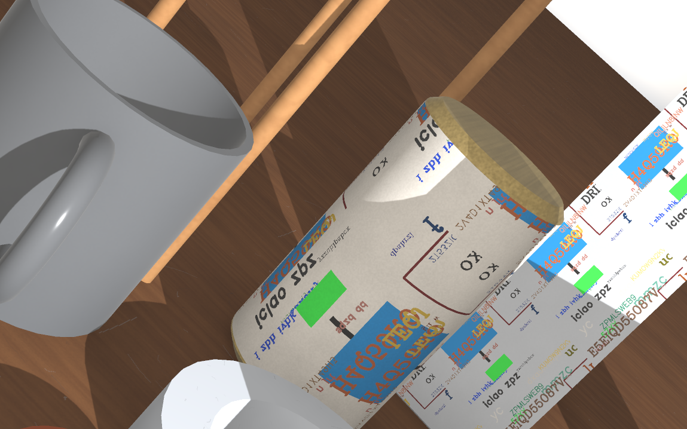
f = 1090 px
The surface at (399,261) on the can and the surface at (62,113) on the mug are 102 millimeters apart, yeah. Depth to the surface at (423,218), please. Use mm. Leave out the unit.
292
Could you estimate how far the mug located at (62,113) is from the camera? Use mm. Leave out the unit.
237
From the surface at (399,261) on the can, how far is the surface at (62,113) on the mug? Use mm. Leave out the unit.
102
